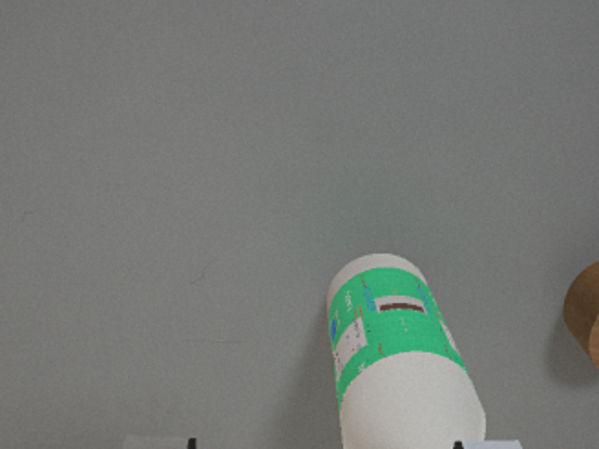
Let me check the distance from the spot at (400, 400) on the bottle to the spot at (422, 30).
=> 14.3 centimeters
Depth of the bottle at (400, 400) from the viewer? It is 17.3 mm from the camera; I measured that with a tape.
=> I think there's been a mix-up: it looks like 17.3 centimeters, not 17.3 mm.
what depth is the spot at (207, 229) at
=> 26.4 centimeters
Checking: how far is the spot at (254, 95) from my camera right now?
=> 24.6 centimeters
